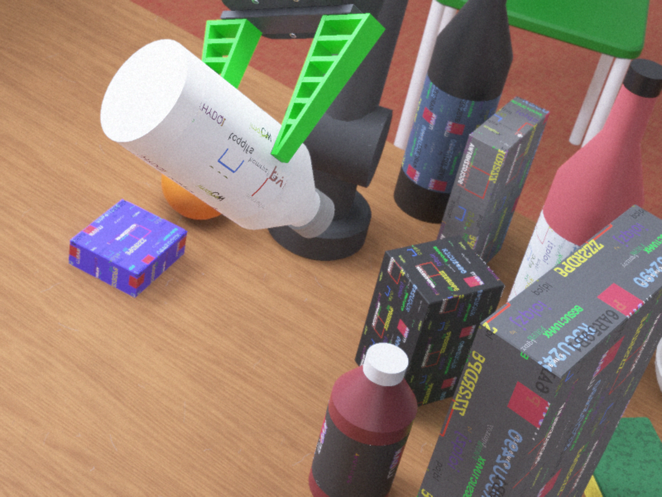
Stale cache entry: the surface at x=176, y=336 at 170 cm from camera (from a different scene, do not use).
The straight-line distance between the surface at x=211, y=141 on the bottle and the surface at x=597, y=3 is 191.7 cm.
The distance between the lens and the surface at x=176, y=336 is 100.9 cm.
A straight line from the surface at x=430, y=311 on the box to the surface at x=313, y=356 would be 14.8 cm long.
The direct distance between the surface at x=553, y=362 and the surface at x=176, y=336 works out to 44.6 cm.
